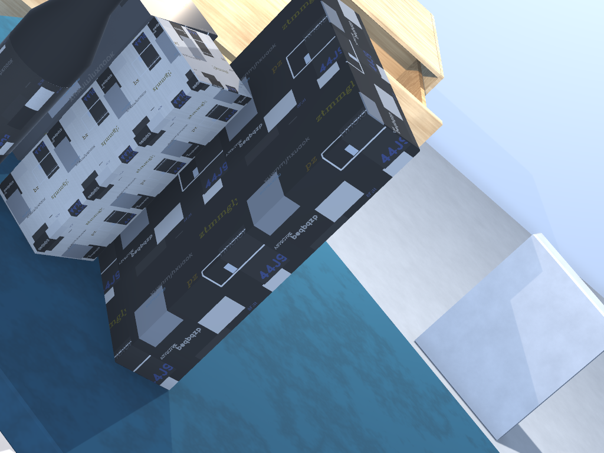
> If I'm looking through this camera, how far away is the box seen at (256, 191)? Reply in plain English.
114 centimetres, roughly.
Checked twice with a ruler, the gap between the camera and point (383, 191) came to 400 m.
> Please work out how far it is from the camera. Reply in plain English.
That 400 m doesn't fit this picture. I'd estimate 399.4 centimetres.
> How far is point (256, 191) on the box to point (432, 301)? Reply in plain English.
They're about 257.4 centimetres apart.
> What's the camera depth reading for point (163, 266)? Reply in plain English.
About 118.9 centimetres.
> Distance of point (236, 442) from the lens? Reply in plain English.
It's about 122.7 centimetres away.
